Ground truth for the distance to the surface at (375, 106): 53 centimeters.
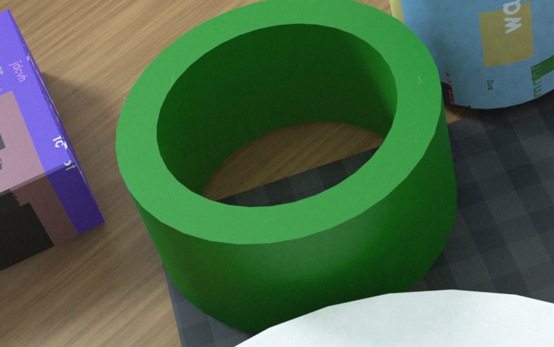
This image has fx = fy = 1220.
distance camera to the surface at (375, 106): 53 centimeters
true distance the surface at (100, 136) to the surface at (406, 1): 16.7 centimeters
